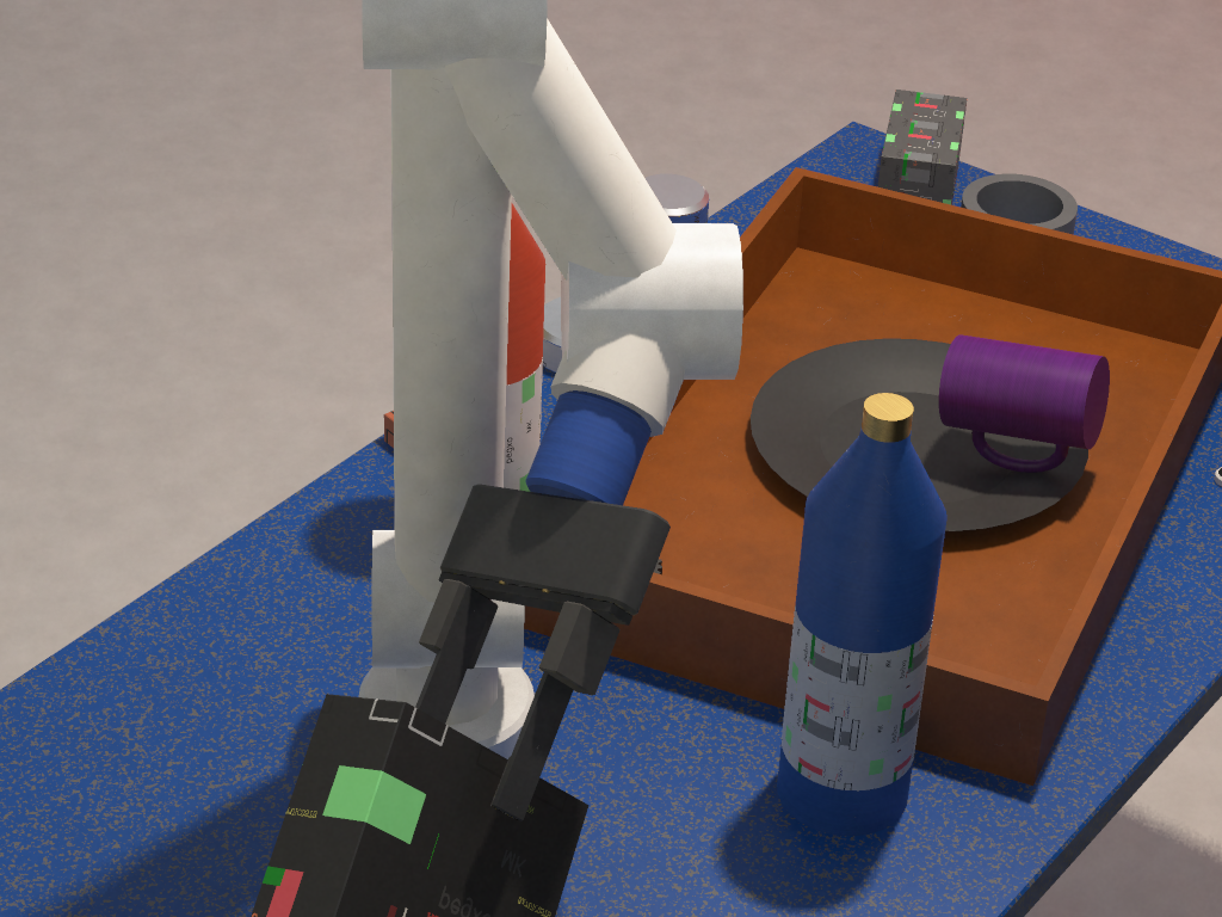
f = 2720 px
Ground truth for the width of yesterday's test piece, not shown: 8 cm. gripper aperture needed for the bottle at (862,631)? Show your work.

Distance from the camera ≈ 171.2 cm
Edge pixels: (795, 605), (932, 622)
Size in pixels = √((932 - 795)² + (622 - 605)²) = 138 px
True size = distance from the camera × size in pixels / focal length = 171.2 × 138 / 2720 = 8.7 cm
